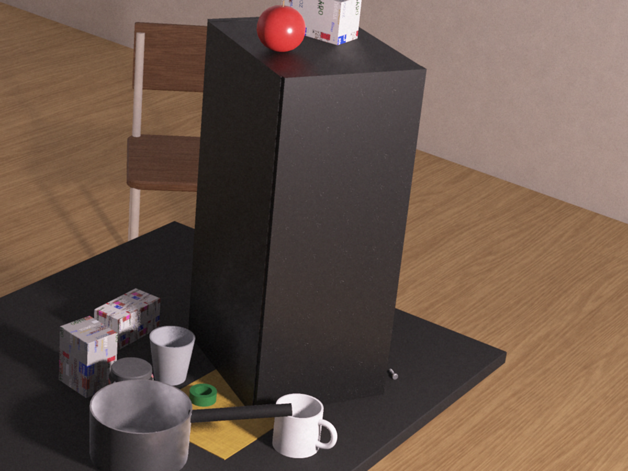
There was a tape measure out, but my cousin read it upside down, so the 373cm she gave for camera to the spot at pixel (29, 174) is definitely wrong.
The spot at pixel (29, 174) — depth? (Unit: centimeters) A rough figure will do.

About 545cm

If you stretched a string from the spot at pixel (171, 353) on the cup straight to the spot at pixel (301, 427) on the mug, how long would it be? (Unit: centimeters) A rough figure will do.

About 31cm

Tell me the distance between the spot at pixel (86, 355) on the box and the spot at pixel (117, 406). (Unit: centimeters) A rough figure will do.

About 13cm

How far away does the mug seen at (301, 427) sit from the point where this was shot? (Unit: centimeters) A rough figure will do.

About 235cm

